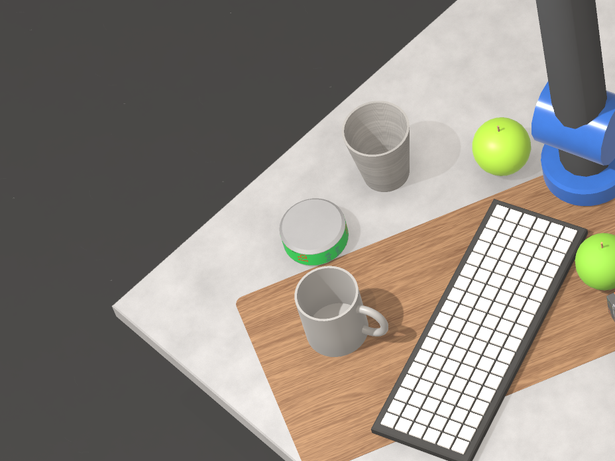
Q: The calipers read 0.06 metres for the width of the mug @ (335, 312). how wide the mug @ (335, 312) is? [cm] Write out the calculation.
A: Actual span = 6.0 cm, as given
No estimate is needed, so the answer is 6.0 cm.
